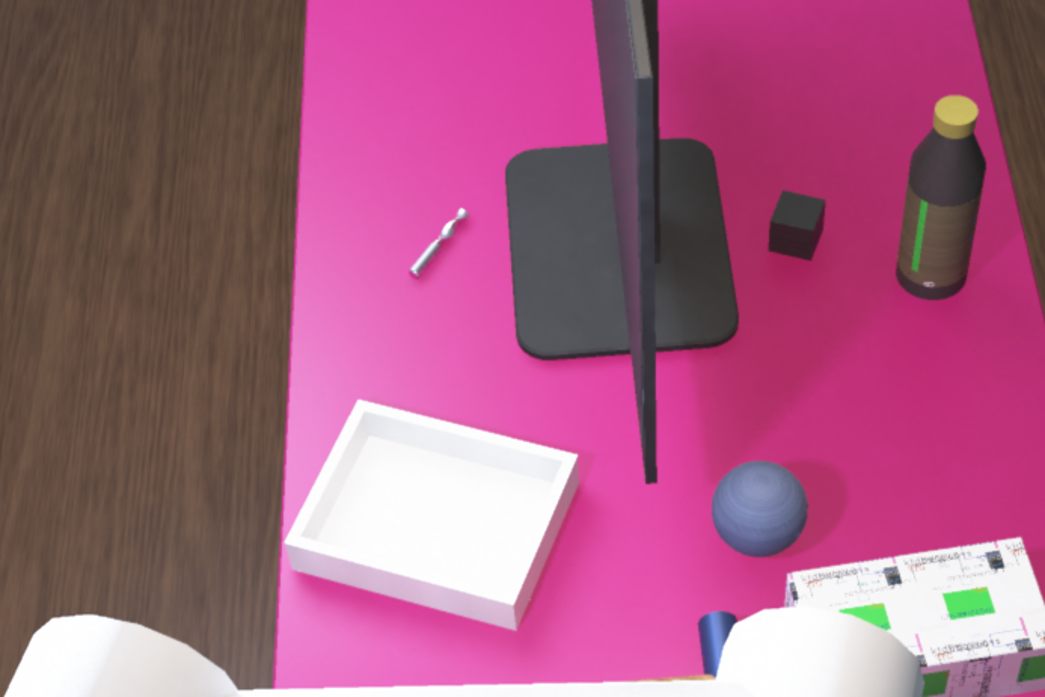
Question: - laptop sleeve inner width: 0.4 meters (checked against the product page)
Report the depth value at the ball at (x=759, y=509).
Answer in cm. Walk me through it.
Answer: True span: about 6.4 cm
Endpoints: (726, 542), (792, 476)
Span in pixels = sqrt((792 - 726)^2 + (542 - 476)^2) = 93 px
Focal length: about 2010 px
Distance = focal length * true span / span in pixels = 2010 * 6.4 / 93 = 138.3 cm
